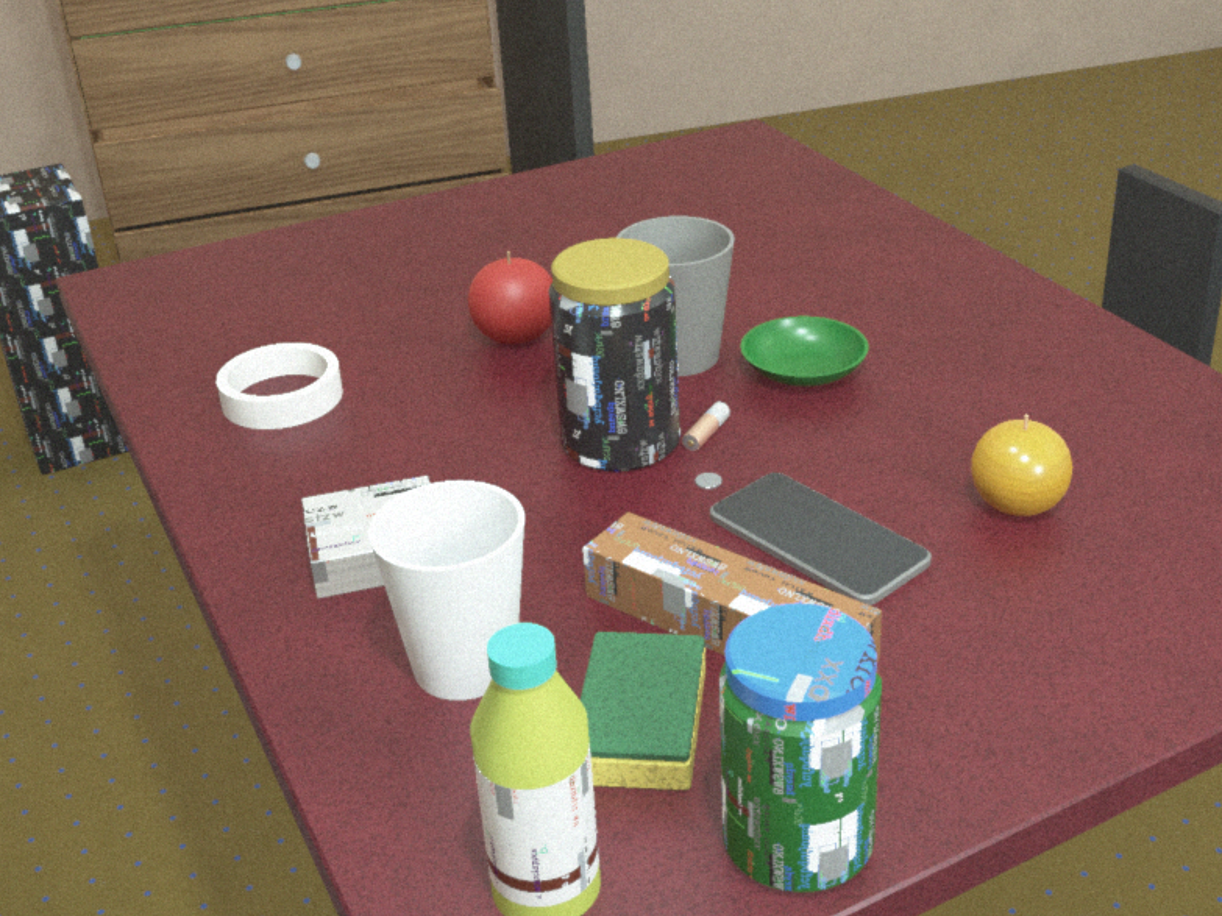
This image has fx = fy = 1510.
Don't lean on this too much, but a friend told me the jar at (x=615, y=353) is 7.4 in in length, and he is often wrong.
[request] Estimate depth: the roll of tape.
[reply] 44.2 in
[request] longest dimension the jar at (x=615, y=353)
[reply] 6.3 in
